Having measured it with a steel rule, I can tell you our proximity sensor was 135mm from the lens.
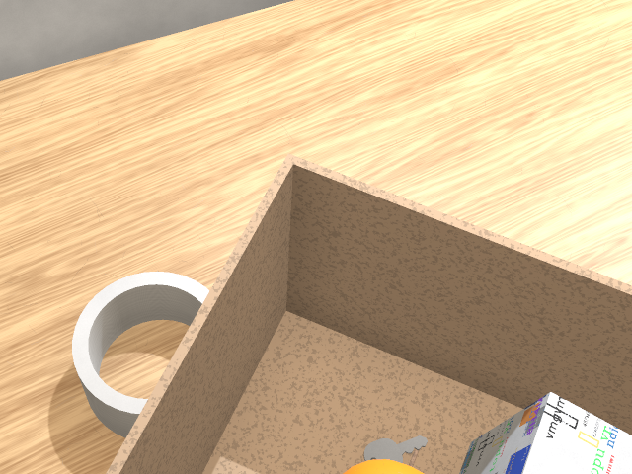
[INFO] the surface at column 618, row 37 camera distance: 820mm.
